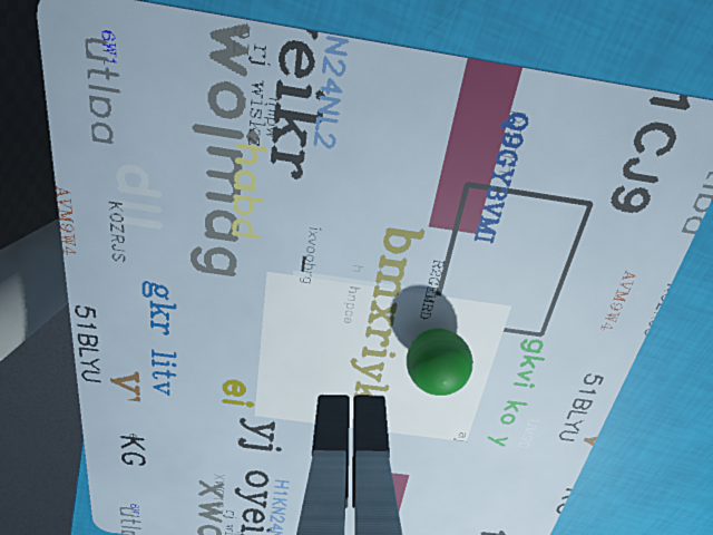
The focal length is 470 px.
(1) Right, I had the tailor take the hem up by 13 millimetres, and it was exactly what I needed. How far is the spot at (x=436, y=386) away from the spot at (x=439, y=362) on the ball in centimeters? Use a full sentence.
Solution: Taking depth into account, the spot at (x=439, y=362) on the ball and the spot at (x=436, y=386) are 1.4 centimetres apart.
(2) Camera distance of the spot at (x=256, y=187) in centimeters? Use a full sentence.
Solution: The depth of the spot at (x=256, y=187) is 25.8 centimetres.
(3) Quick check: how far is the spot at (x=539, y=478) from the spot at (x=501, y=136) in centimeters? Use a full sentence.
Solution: A straight line from the spot at (x=539, y=478) to the spot at (x=501, y=136) would be 25.5 centimetres long.
